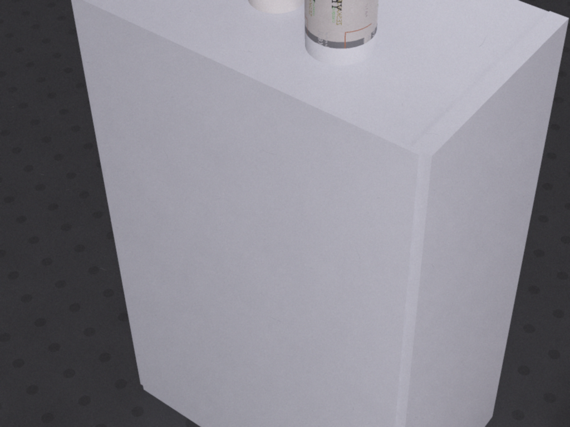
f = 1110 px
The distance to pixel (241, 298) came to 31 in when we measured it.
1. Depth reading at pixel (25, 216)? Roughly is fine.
The camera is 45 in from pixel (25, 216).
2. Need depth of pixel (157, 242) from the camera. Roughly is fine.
Depth: 32 in.
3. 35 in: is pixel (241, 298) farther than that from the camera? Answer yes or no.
no
